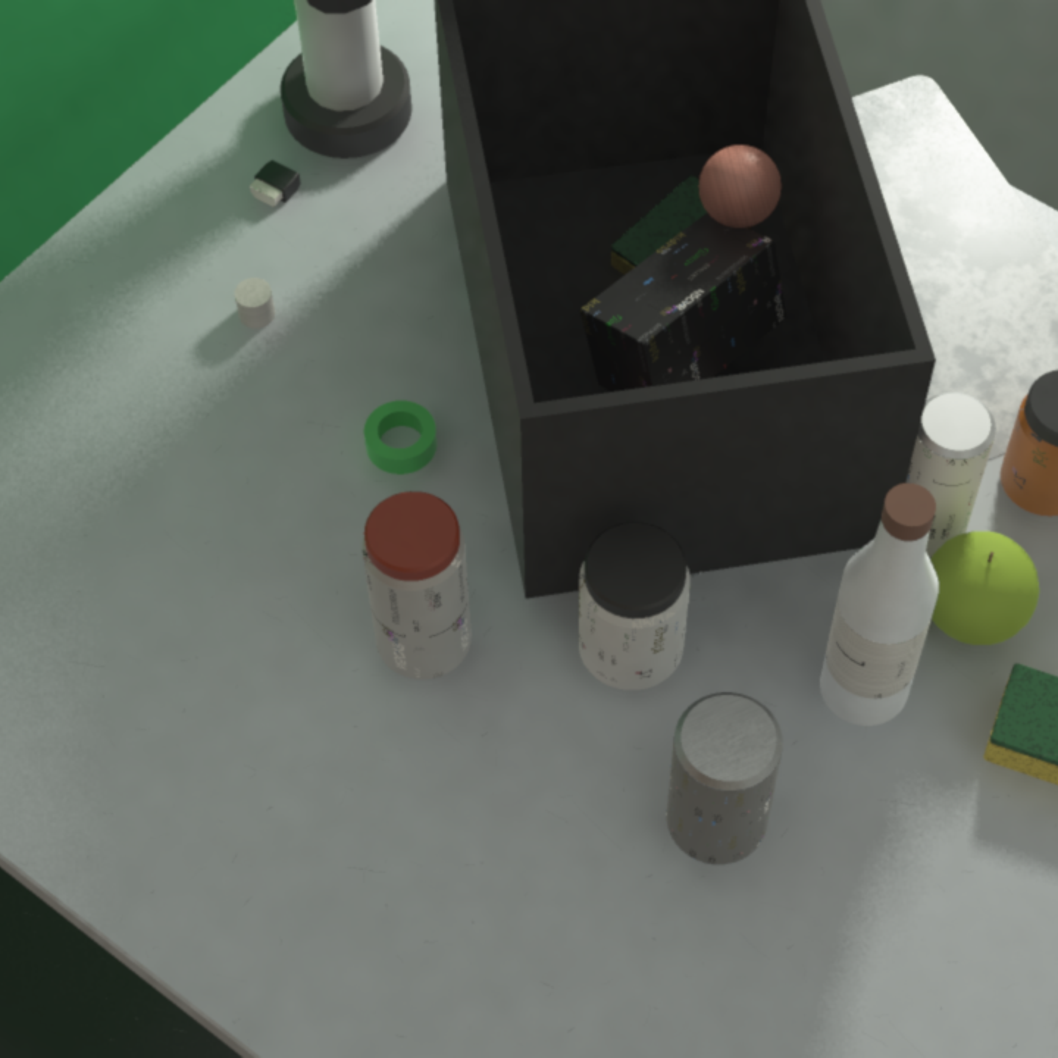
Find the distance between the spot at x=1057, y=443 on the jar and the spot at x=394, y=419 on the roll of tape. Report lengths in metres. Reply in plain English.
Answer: A string stretched from the spot at x=1057, y=443 on the jar to the spot at x=394, y=419 on the roll of tape would measure 0.47 metres.
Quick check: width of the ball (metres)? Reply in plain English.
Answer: Edge to edge, the ball spans 0.05 metres.
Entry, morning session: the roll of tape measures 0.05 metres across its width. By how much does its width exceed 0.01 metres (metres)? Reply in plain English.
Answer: That comes to 0.04 metres.
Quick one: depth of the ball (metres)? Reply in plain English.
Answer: The distance from the camera to the ball is 1.5 metres.
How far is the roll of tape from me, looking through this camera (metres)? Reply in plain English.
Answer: The distance from the camera to the roll of tape is 1.58 metres.
